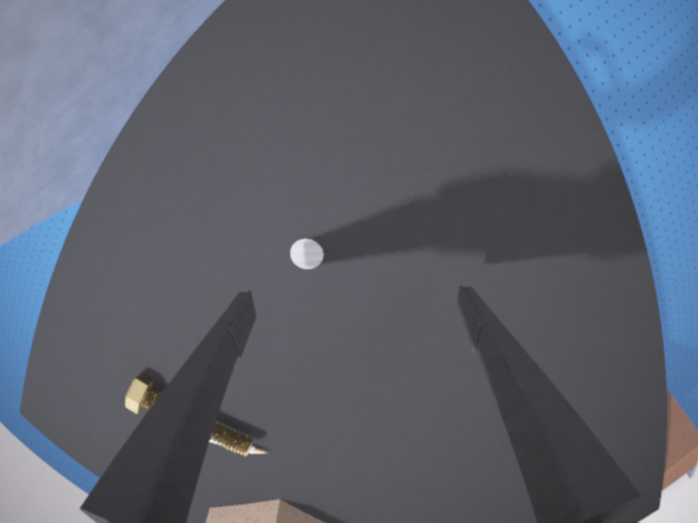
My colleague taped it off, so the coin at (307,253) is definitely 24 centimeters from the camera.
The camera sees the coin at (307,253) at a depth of 24 centimeters.
